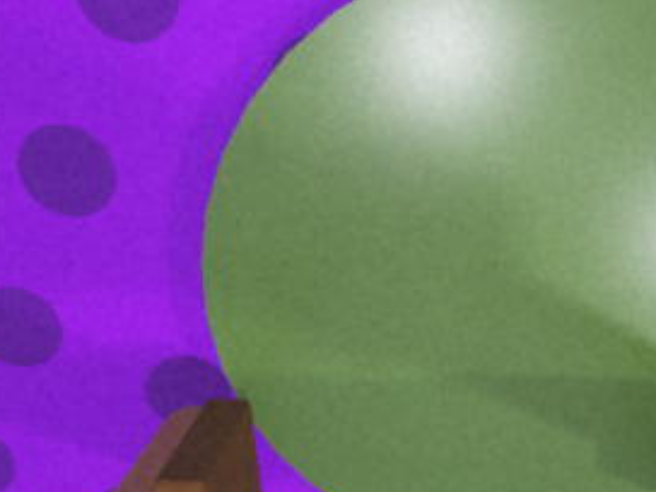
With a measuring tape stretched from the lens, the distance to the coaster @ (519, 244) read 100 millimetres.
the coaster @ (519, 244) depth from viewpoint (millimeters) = 100
